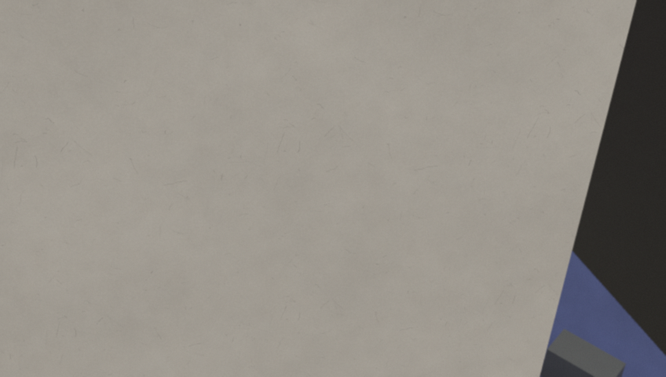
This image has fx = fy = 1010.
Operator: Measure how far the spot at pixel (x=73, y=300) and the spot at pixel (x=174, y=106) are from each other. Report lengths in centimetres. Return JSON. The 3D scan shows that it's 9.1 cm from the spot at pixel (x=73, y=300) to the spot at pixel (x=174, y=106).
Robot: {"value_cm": 9.1}
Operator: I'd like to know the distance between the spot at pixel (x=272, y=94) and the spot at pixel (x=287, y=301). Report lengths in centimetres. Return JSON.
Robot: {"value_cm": 9.2}
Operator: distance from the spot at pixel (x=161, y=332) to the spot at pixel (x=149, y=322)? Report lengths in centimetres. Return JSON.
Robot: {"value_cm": 0.7}
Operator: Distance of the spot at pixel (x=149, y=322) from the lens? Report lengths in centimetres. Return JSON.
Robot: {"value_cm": 36.1}
